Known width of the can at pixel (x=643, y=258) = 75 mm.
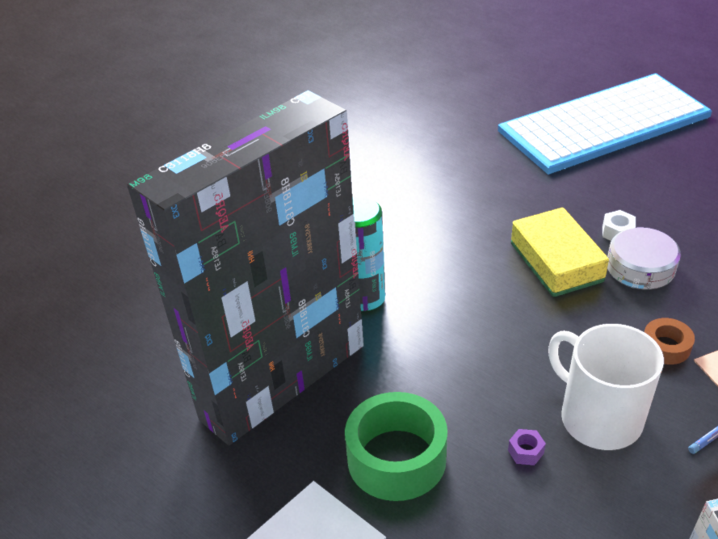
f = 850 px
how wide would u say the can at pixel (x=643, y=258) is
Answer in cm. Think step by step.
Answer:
Actual span = 7.5 cm (given)
So the width is 7.5 cm.
